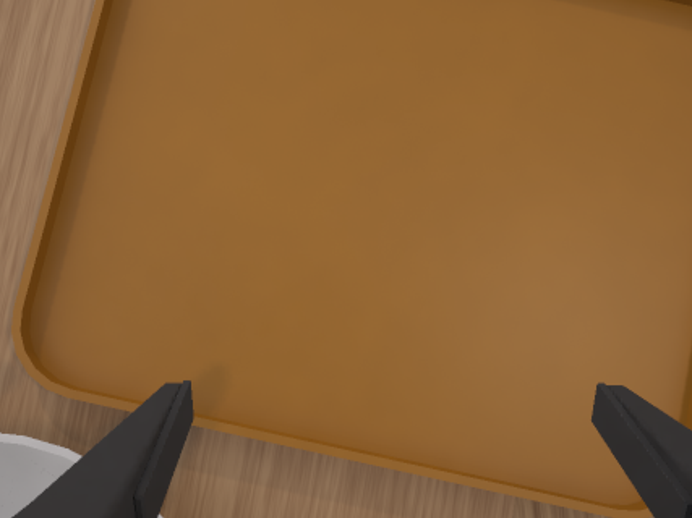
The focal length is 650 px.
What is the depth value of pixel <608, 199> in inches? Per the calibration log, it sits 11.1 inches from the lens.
11.1 inches.
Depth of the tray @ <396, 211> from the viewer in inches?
10.9 inches.
